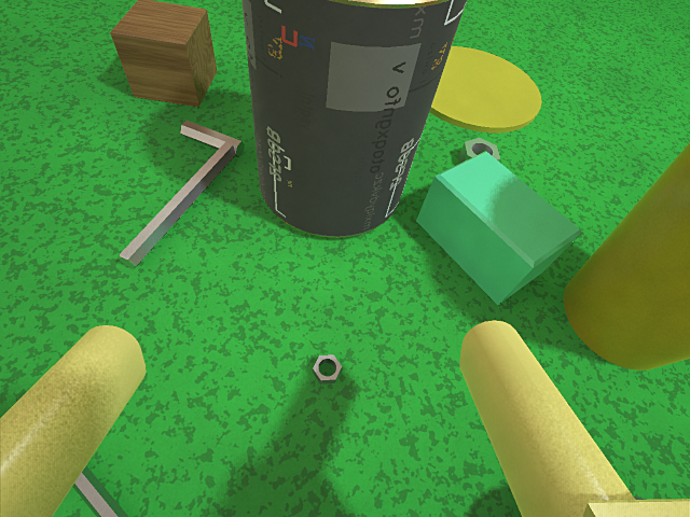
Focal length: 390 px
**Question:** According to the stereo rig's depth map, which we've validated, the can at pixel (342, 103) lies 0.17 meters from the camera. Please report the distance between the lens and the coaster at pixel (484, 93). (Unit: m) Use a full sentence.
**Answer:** Along the camera's viewing axis, the coaster at pixel (484, 93) is 0.361 meters out.

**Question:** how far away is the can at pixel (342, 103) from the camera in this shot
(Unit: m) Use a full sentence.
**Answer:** The camera sees the can at pixel (342, 103) at a depth of 0.17 meters.

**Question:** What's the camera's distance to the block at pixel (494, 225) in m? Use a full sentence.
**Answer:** Seen from the camera, the block at pixel (494, 225) lies at a depth of 0.216 meters.

